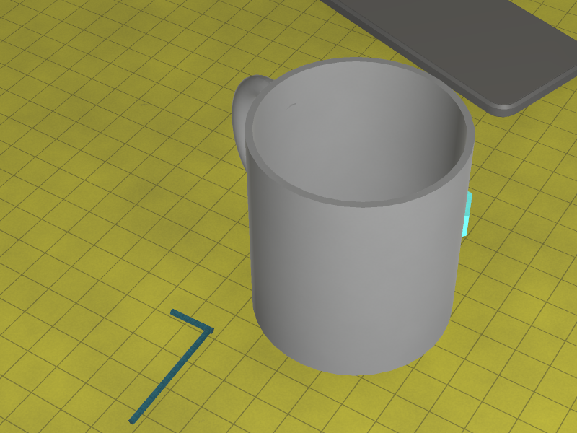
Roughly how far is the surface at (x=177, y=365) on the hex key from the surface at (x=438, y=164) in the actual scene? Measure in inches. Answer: 5.5 in.
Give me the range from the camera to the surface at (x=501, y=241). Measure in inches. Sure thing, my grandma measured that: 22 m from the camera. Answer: About 22 in, going by the photo. Is 22 m a typo?
